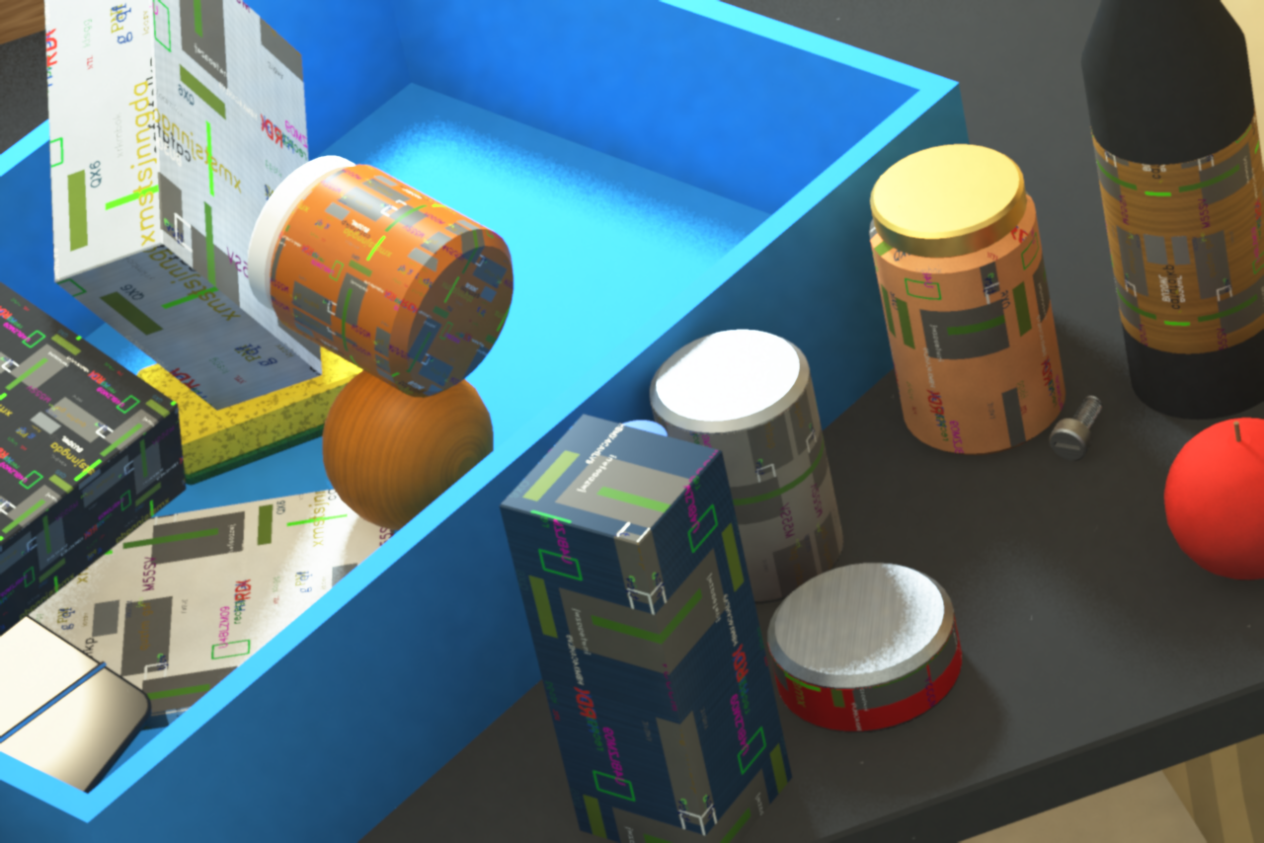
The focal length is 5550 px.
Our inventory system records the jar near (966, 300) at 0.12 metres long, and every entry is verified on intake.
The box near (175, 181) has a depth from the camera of 2.13 metres.
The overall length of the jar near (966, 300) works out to 0.12 metres.
